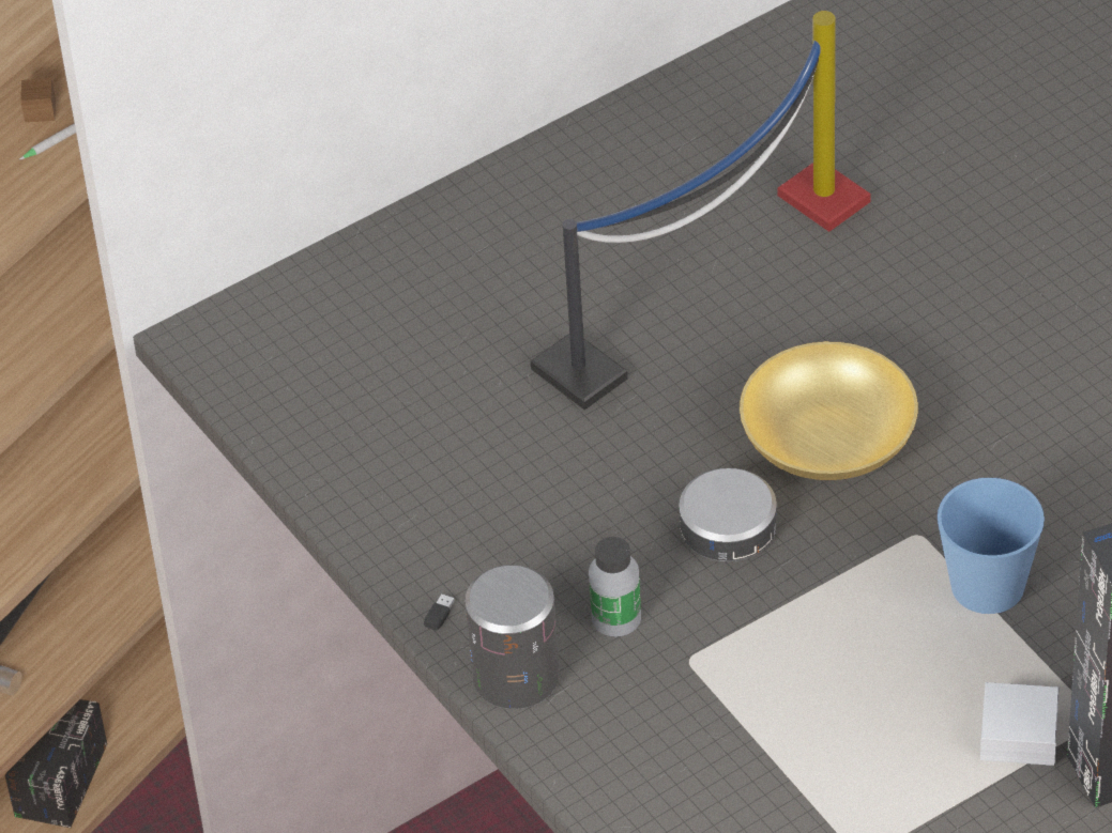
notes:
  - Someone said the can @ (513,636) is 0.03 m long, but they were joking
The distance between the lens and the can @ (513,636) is 3.51 m.
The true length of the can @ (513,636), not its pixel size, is 0.13 m.
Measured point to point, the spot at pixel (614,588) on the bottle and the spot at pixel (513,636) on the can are 0.12 m apart.
